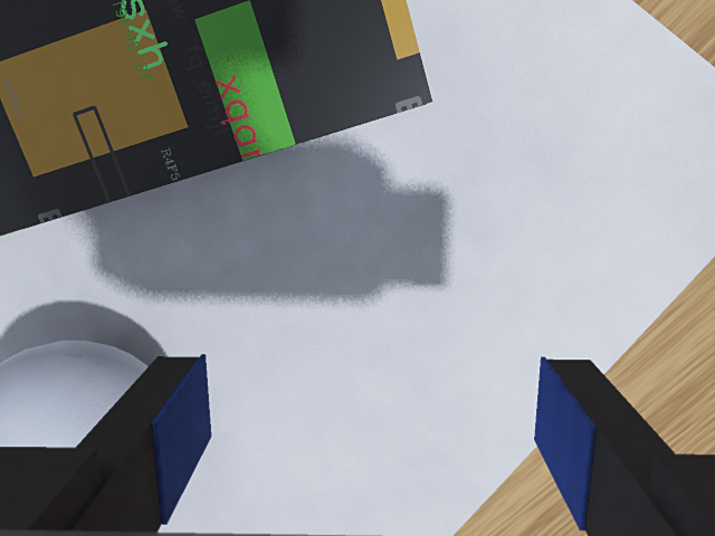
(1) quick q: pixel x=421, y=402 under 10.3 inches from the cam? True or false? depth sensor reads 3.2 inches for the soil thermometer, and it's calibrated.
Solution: True.
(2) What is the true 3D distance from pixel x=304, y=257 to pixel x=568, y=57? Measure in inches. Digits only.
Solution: 4.3
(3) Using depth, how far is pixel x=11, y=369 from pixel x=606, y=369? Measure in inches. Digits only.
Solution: 7.8
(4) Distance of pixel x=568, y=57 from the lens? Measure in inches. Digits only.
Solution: 7.4
